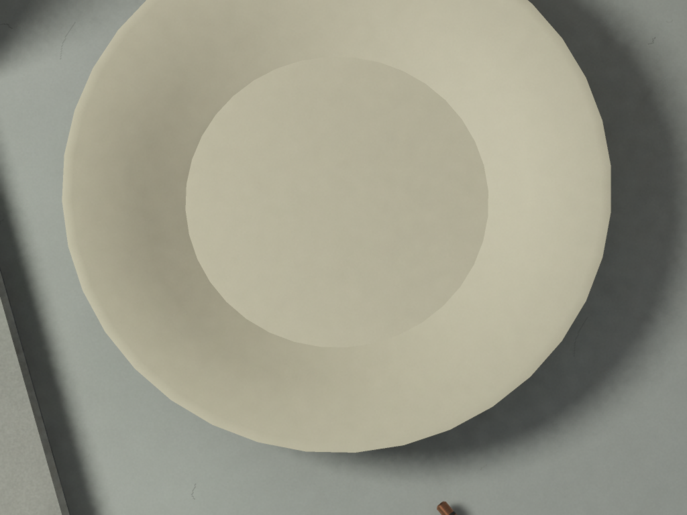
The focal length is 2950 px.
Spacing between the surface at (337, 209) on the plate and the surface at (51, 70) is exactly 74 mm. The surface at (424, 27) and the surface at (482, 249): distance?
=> 53 mm
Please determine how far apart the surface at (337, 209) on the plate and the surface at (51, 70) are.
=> 74 mm
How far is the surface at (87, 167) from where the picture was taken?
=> 656 mm
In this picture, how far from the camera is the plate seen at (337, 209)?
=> 666 mm
